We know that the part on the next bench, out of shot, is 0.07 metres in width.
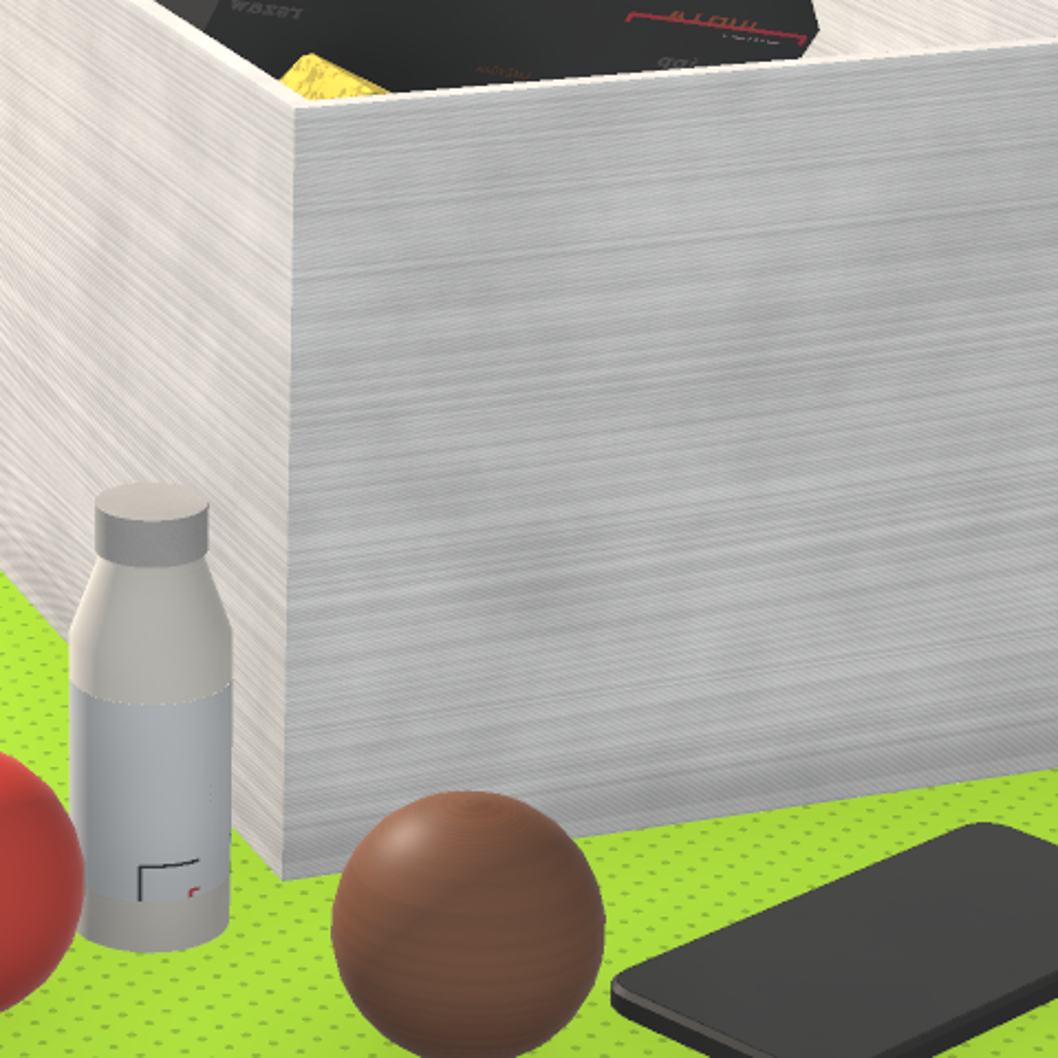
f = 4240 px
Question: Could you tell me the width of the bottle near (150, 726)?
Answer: ~0.042 metres.

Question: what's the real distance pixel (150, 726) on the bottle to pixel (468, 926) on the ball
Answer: ~0.117 metres.

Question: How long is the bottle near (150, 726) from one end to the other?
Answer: ~0.125 metres.

